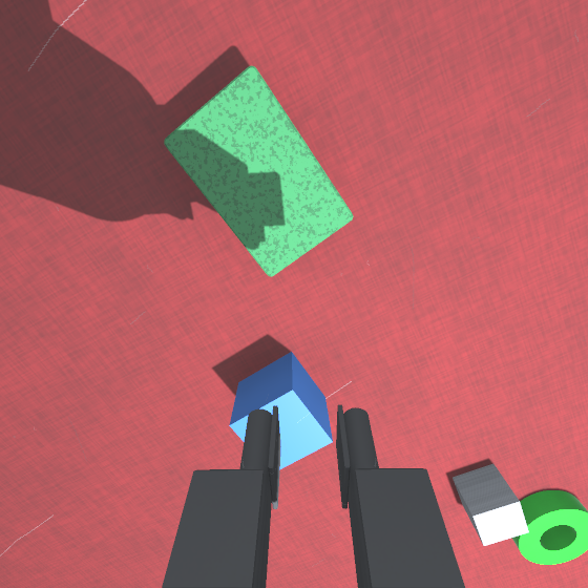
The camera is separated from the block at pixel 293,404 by 22.9 centimeters.
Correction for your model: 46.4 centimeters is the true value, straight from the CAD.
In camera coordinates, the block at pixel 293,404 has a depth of 46.4 centimeters.
